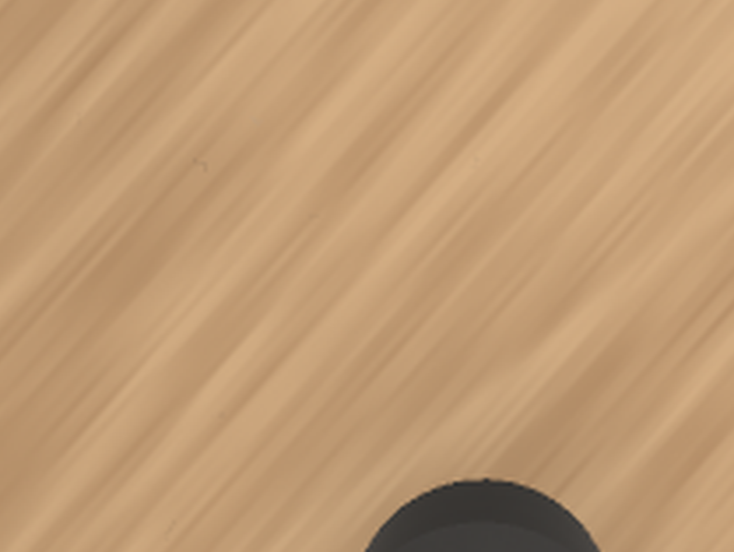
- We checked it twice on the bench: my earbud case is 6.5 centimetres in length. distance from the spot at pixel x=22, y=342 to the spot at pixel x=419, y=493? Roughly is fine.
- About 10 centimetres.
